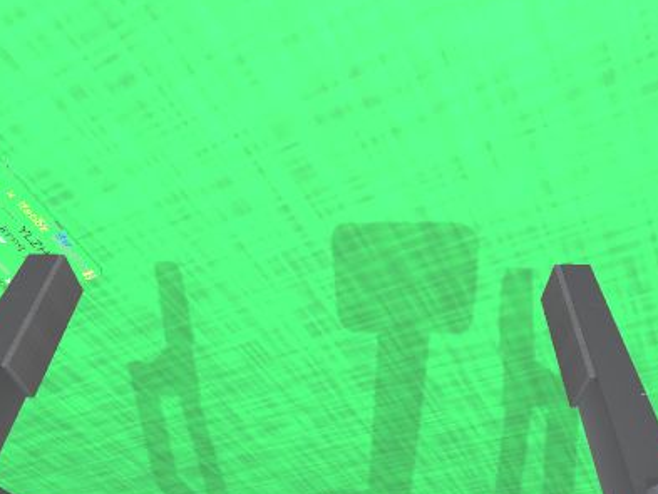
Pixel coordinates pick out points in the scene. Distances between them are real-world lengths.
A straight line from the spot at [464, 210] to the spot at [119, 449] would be 22 centimetres long.
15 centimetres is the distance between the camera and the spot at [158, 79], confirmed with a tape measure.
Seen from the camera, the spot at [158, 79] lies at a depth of 15 centimetres.
